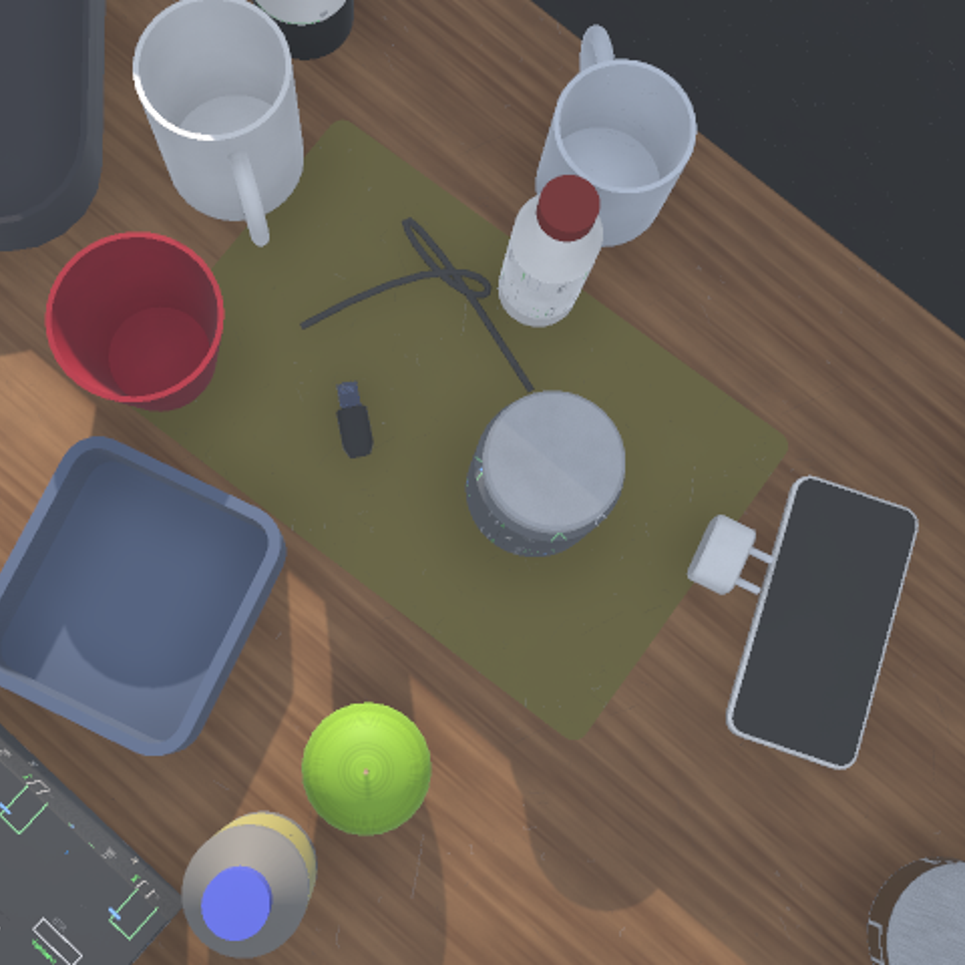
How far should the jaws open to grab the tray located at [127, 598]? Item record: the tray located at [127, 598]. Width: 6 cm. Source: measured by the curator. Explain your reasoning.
Actual span ≈ 6.0 cm (given)
So the width is 6.0 cm.
